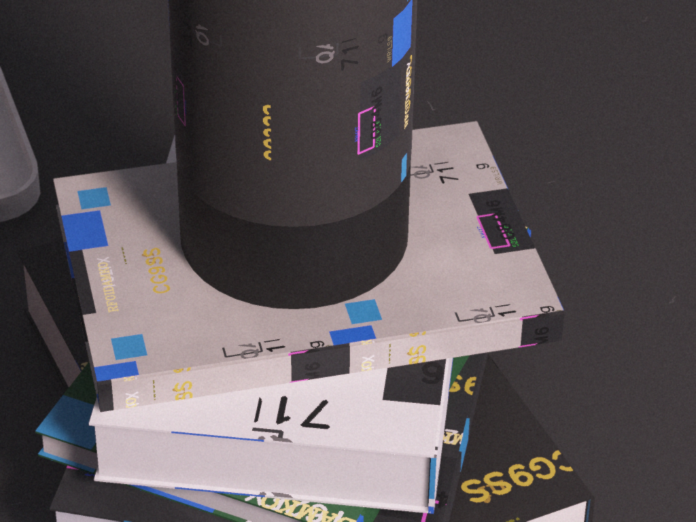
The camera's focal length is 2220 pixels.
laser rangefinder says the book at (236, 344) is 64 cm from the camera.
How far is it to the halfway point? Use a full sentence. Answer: Going by the figure you gave, it's 32 cm.
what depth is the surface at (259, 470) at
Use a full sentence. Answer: Seen from the camera, the surface at (259, 470) lies at a depth of 63.8 cm.
